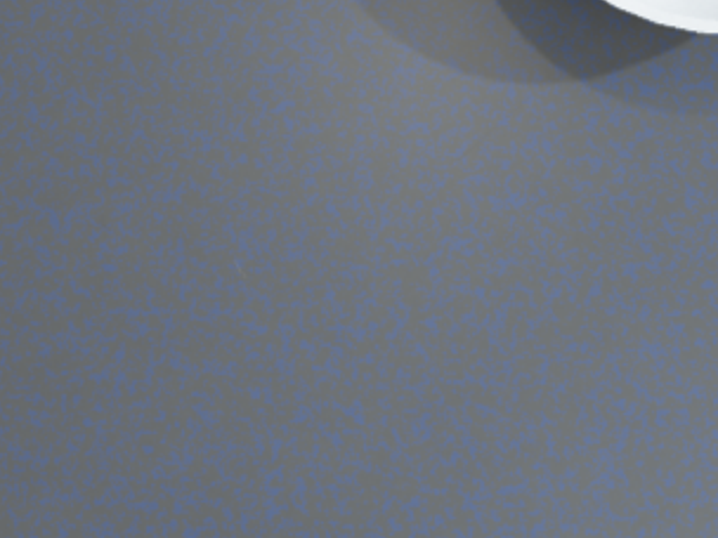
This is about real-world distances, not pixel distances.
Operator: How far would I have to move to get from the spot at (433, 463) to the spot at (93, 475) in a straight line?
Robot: 3.2 inches
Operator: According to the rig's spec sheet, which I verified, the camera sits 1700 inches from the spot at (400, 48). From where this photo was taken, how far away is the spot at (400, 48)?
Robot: 1700 inches can't be right. It looks like about 11.6 inches.
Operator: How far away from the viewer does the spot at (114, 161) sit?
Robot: 11.4 inches
